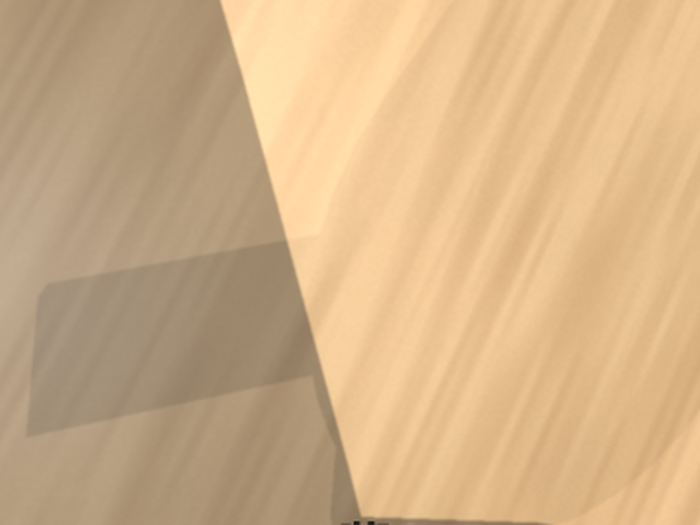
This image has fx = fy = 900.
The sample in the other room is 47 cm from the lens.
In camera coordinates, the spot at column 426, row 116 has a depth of 13.3 cm.
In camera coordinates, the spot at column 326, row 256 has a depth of 12.9 cm.
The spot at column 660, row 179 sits 14.2 cm from the camera.
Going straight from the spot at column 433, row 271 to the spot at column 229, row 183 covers 3.2 cm.
